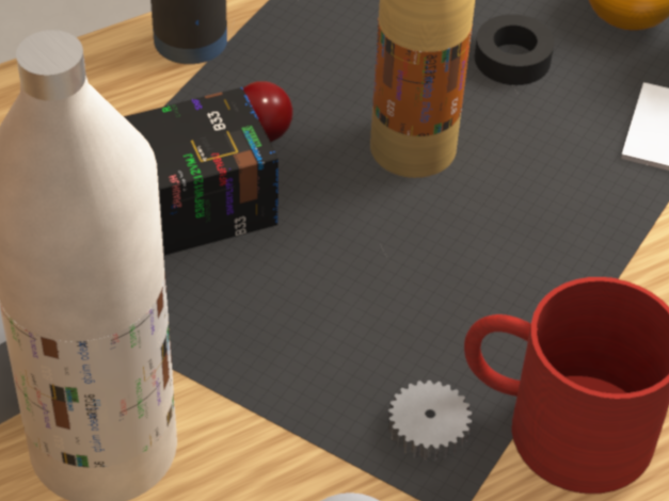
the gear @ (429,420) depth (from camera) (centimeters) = 96.4
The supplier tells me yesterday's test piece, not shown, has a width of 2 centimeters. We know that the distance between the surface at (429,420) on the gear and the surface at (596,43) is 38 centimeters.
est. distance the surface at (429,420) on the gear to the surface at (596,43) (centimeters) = 38
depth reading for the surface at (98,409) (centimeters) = 86.6
